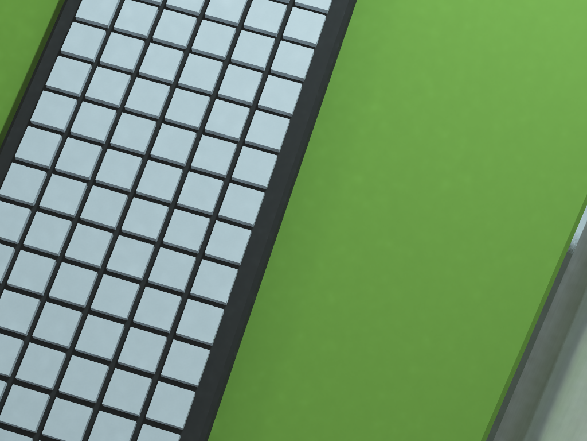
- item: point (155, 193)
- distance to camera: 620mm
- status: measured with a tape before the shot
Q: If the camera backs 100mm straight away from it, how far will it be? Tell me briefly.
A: It works out to 720mm.
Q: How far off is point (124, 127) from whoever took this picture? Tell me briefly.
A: In camera coordinates, point (124, 127) has a depth of 633mm.
